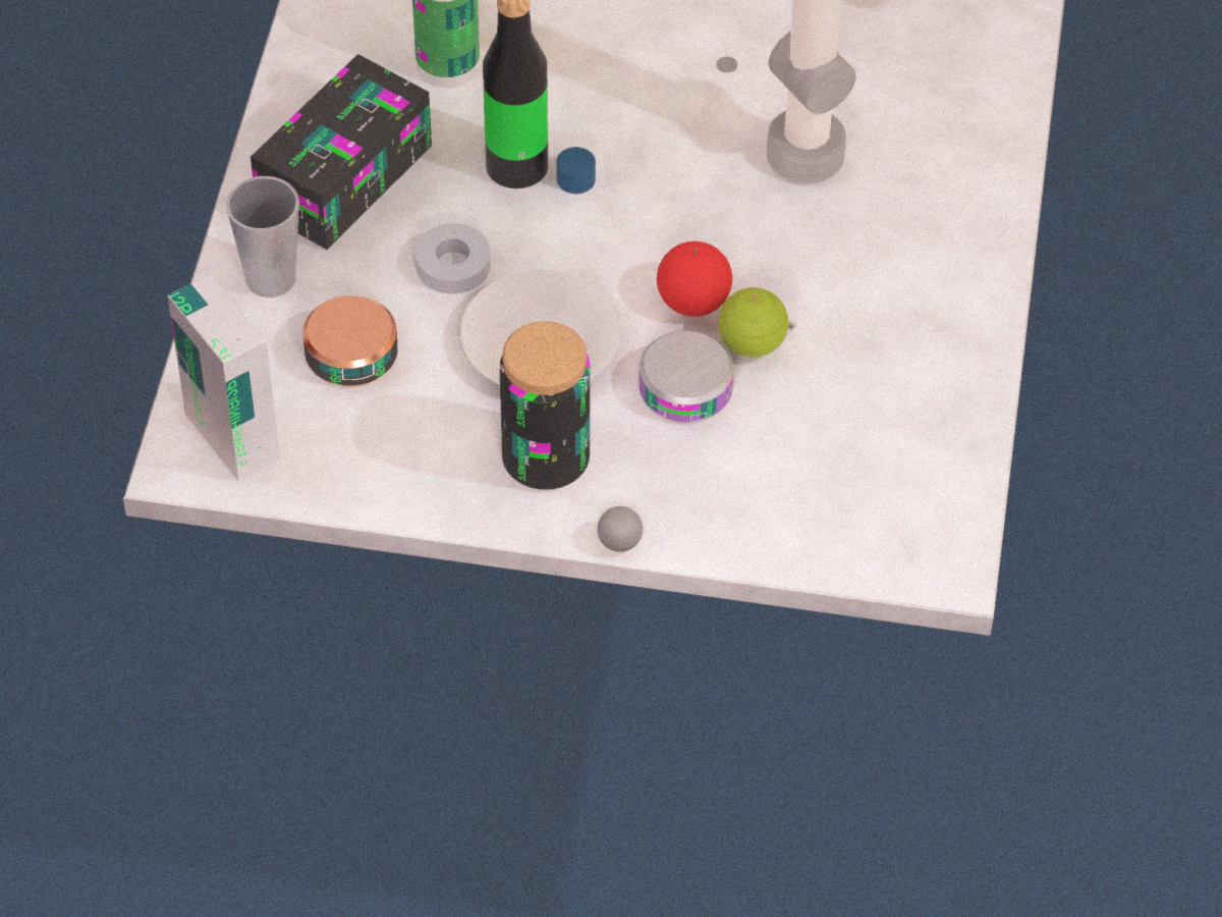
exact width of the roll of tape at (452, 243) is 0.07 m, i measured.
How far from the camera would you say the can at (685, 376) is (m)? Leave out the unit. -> 3.06
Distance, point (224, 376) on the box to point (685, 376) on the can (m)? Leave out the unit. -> 0.43
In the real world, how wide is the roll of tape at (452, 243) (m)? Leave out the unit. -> 0.07
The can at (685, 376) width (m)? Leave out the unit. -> 0.08
